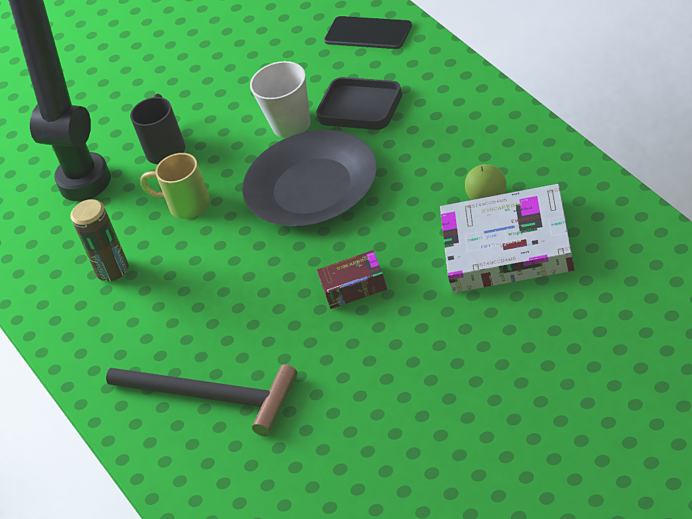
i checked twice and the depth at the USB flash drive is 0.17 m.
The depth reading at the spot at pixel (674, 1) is 4.45 m.
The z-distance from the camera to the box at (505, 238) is 2.81 m.
